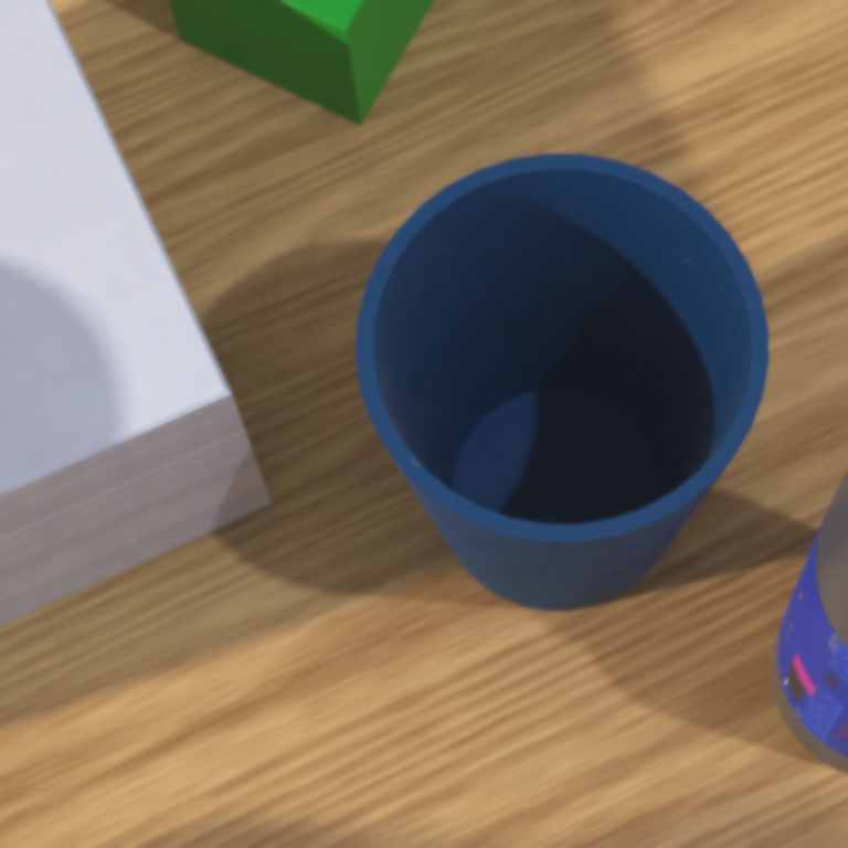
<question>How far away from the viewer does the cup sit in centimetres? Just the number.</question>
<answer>49.8</answer>
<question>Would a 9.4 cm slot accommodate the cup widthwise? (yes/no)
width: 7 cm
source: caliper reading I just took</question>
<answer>Yes.</answer>
